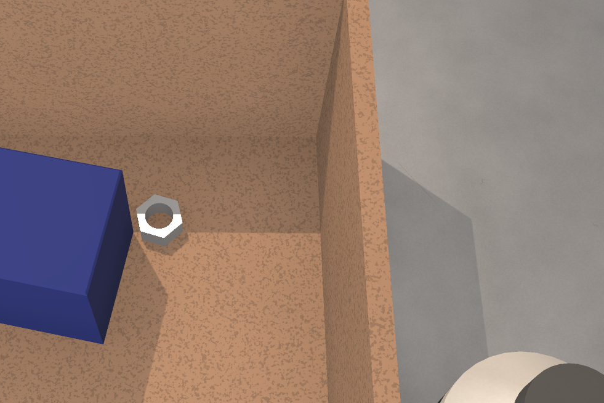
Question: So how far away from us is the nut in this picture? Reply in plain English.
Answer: The distance from the camera to the nut is 44.5 cm.

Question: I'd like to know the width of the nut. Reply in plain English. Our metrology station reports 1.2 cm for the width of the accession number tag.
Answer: Measured across, the nut comes to 1.9 cm.

